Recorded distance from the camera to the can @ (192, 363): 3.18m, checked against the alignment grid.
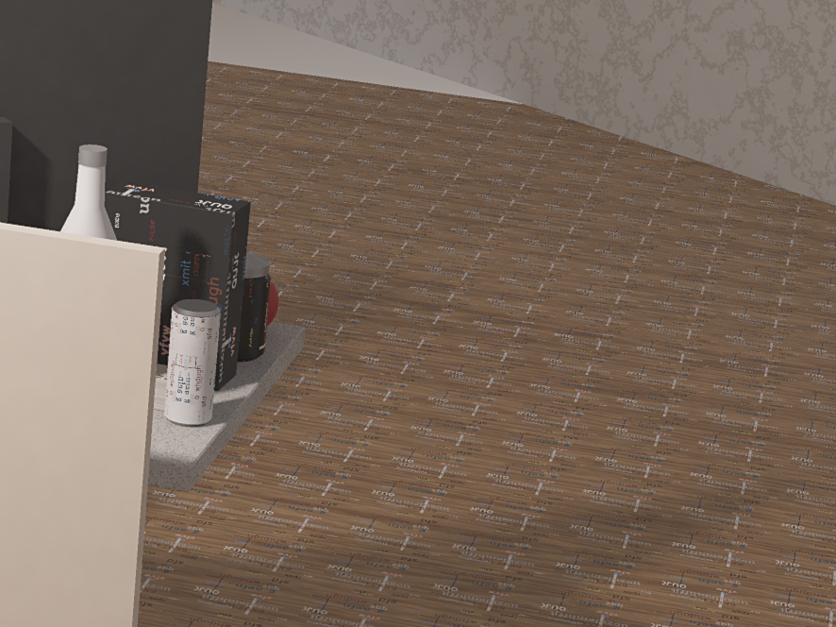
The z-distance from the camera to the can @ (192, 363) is 3.18m.
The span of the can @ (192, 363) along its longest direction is 0.17m.
